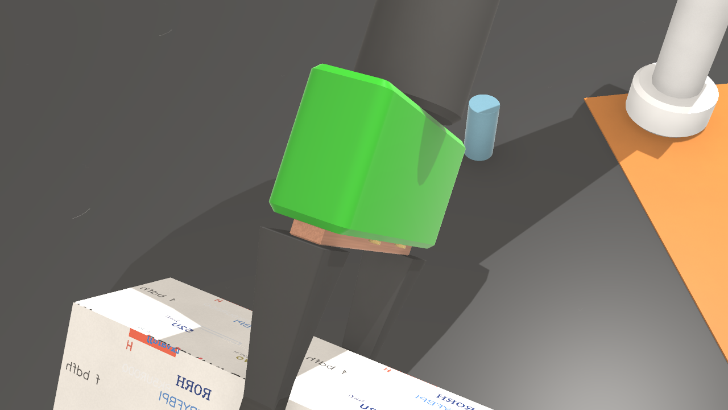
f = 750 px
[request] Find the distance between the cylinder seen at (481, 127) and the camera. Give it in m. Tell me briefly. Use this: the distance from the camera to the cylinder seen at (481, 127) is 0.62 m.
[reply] I'll go with the given 0.62 m.
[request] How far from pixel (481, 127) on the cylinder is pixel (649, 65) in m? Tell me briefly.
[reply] It comes to 0.184 m.
